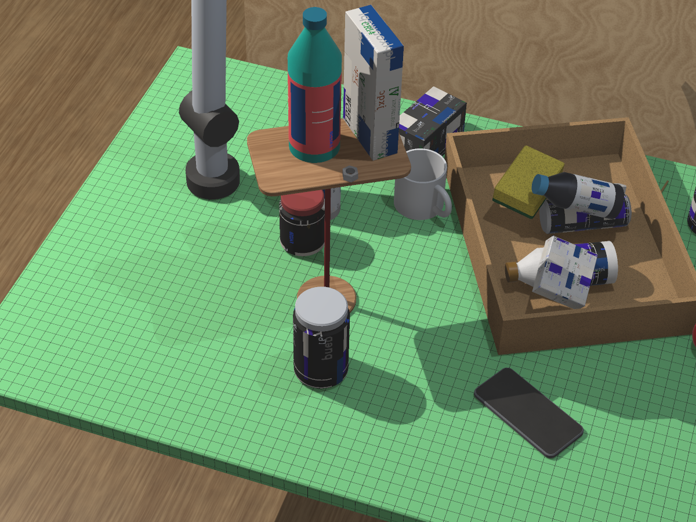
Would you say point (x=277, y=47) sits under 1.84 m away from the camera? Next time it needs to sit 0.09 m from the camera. no
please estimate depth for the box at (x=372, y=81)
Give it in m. 1.82 m
